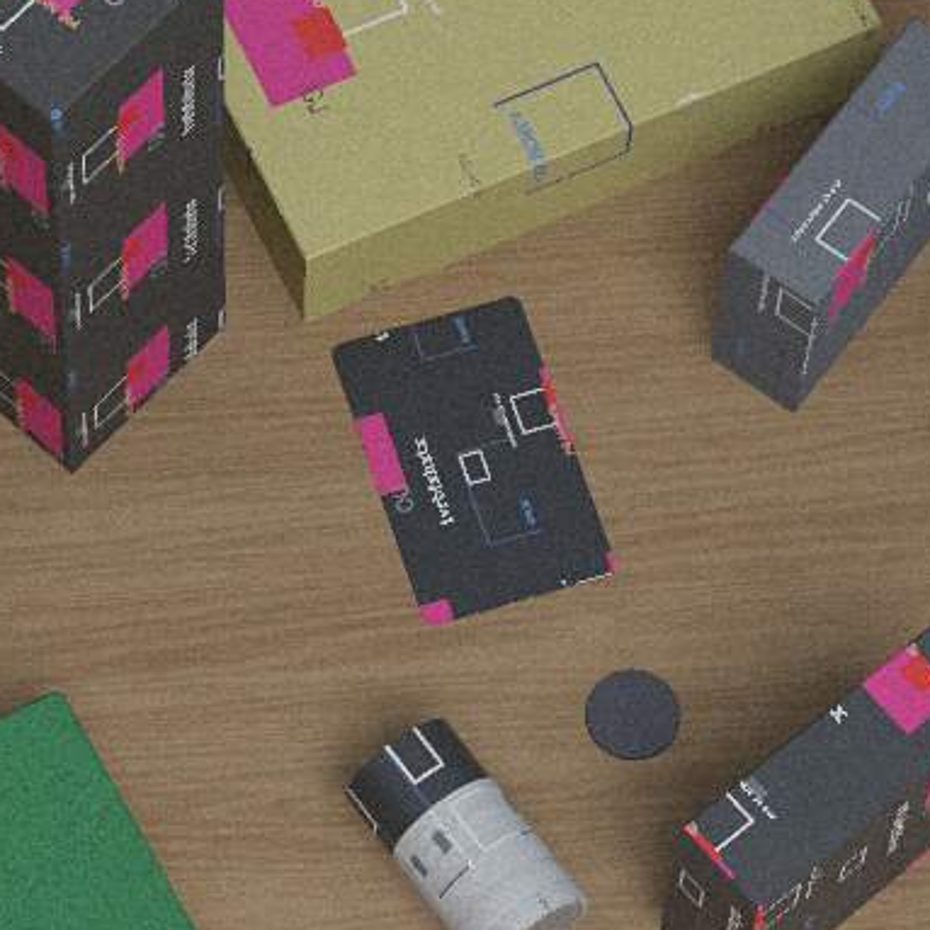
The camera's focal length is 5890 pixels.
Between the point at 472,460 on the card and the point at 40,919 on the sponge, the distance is 0.18 m.
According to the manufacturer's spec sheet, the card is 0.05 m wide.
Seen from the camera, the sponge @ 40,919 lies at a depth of 1.4 m.
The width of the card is 0.05 m.
